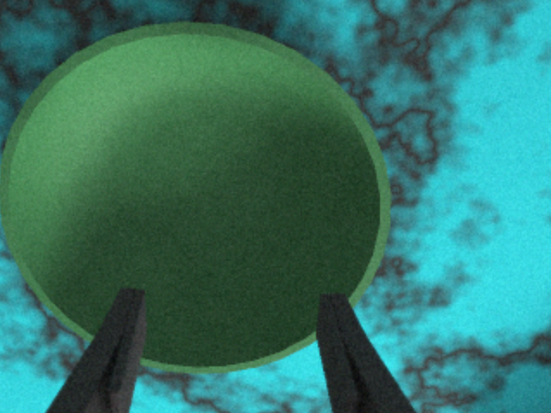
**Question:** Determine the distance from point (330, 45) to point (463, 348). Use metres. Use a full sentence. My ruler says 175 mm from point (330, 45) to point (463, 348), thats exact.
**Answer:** Measured in 3D, the distance from point (330, 45) to point (463, 348) is 0.175 metres.

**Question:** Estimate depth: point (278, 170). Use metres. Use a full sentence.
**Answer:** Measured from the camera, point (278, 170) is 0.248 metres away.

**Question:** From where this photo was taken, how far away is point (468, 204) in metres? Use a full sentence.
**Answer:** The distance from the camera to point (468, 204) is 0.266 metres.

